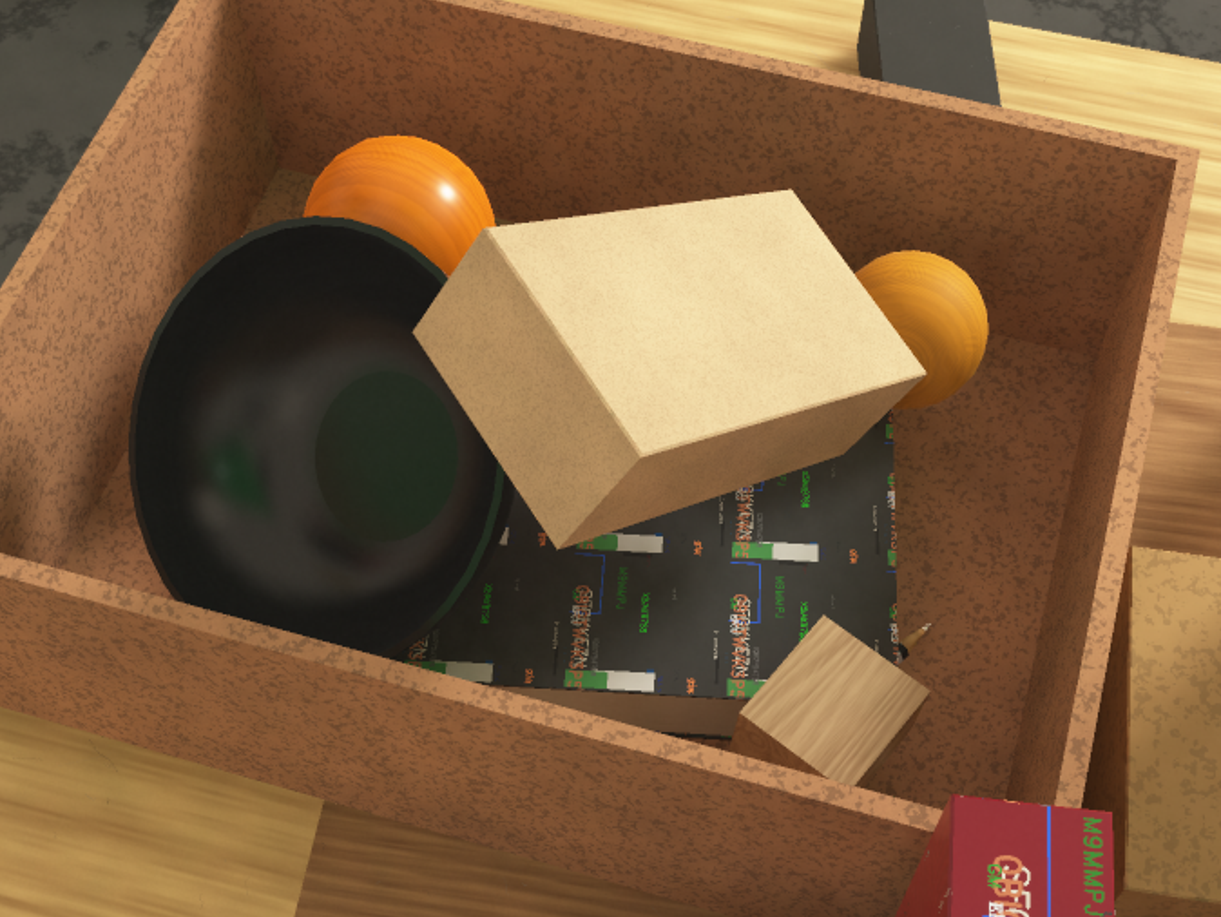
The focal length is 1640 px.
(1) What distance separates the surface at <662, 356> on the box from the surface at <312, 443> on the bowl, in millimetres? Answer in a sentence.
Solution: A string stretched from the surface at <662, 356> on the box to the surface at <312, 443> on the bowl would measure 183 millimeters.
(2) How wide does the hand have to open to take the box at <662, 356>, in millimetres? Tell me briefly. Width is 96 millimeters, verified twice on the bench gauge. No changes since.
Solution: The true width of the box at <662, 356> is 96 millimeters.
